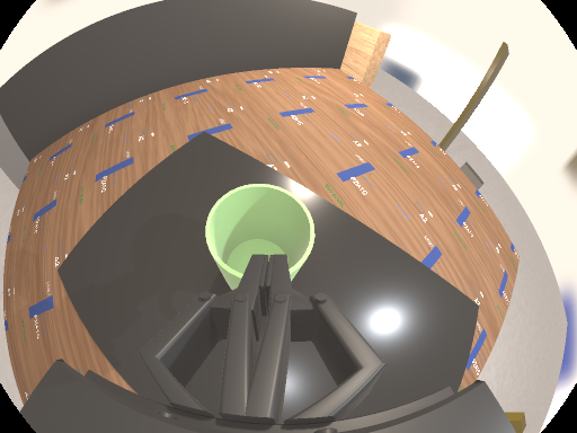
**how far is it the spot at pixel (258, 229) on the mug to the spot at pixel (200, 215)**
0.088 m

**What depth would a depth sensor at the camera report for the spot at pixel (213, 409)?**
0.136 m

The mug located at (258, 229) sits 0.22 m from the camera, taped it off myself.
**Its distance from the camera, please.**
0.22 m

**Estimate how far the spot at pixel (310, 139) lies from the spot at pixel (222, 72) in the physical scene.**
0.383 m

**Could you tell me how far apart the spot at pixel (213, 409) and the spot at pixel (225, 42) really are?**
0.731 m

